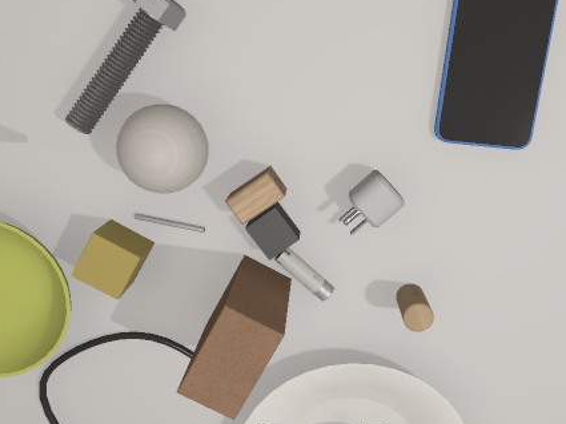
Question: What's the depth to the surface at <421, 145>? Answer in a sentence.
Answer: I'd estimate 0.412m.

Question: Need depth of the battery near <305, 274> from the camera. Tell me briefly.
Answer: 0.427m or so.

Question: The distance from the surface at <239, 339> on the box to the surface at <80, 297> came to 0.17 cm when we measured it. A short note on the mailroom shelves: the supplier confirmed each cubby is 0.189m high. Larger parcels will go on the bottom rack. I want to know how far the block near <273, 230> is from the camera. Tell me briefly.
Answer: Roughly 0.412m.

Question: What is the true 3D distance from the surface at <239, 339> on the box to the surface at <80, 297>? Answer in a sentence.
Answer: It looks closer to 0.171m, so I'd double-check that 0.17 cm.

